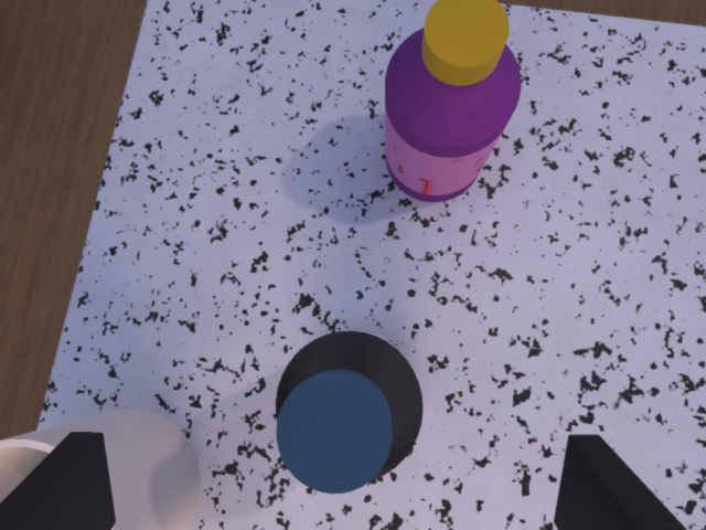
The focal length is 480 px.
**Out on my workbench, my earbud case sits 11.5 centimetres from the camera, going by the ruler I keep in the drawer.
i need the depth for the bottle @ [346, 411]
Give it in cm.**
Roughly 12.4 centimetres.

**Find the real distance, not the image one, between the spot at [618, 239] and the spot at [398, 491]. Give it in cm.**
Around 19.1 centimetres.

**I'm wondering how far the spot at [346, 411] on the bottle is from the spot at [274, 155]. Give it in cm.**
About 21.2 centimetres, straight-line.

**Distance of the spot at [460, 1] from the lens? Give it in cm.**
The depth is 17.3 centimetres.

